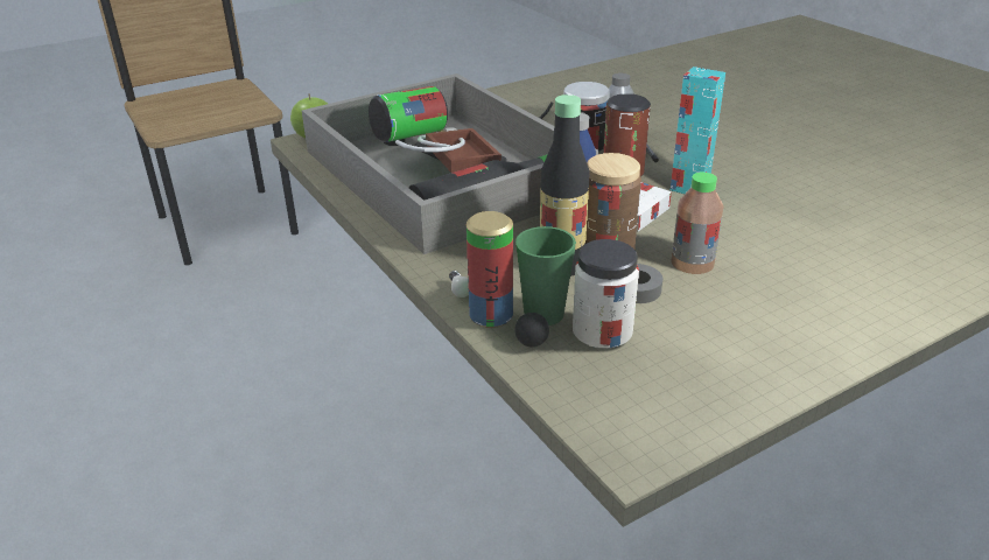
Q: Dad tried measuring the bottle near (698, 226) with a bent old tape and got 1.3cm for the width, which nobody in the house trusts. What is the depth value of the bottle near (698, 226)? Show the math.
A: Real size ~ 5.3 cm
Edges: (677, 220), (720, 225)
Apparent size = sqrt((720 - 677)**2 + (225 - 220)**2) = 43 px
Focal length ~ 830 px
Depth = focal length * real size / apparent size = 830 * 5.3 / 43 = 102.3 cm
